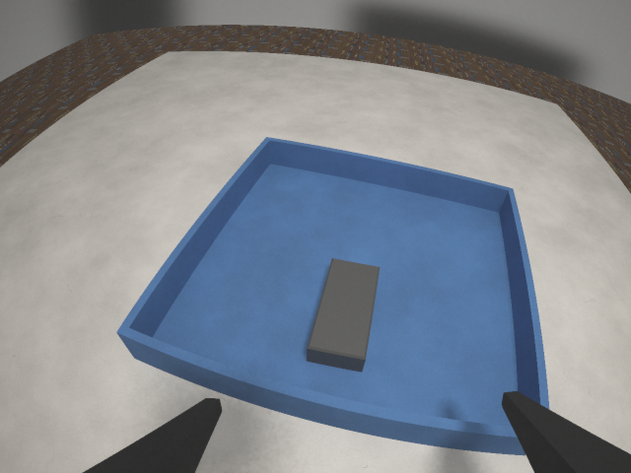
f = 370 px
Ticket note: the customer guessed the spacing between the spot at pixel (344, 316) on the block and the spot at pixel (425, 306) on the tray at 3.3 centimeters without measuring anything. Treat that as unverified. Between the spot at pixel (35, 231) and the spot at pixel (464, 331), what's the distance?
34.4 centimeters

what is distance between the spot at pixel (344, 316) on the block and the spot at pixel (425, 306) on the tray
5.8 centimeters

